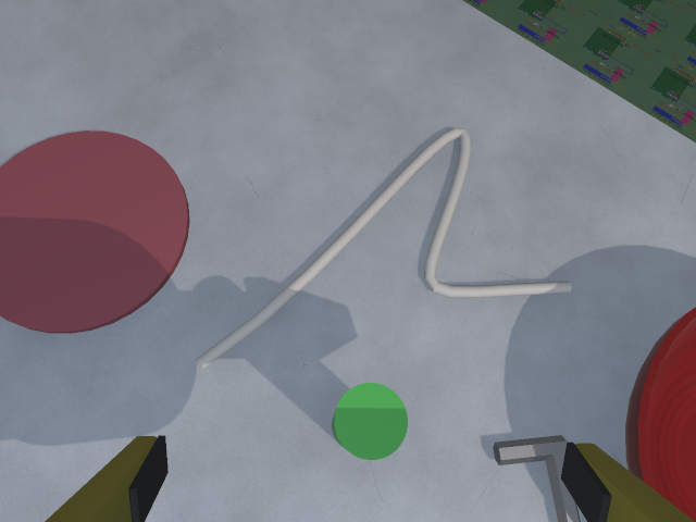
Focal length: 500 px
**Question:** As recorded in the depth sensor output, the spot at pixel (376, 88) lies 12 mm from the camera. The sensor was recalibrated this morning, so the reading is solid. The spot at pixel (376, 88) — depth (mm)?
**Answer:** It looks closer to 273 mm, so I'd double-check that 12 mm.

